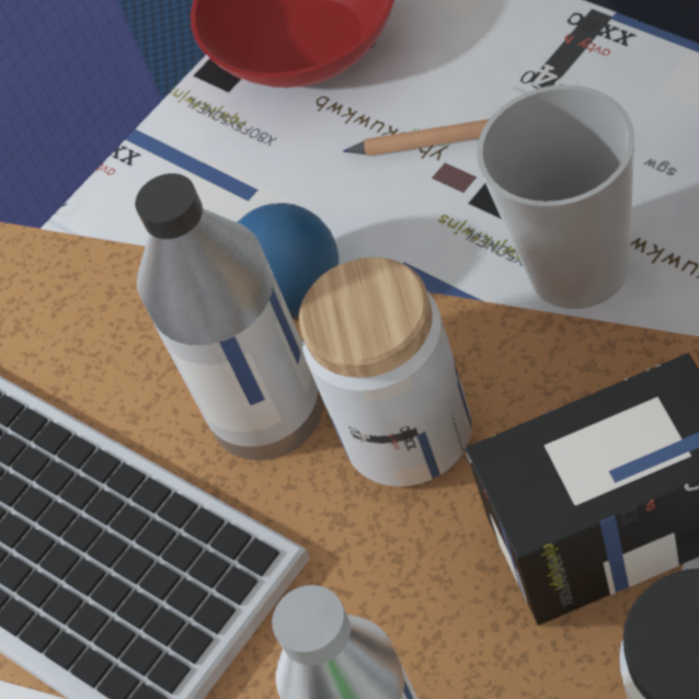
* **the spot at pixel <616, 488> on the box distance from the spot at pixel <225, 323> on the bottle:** 206 millimeters.
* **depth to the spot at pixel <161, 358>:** 1031 millimeters.
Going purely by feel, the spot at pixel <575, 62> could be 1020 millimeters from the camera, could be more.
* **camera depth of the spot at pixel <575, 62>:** 1091 millimeters.
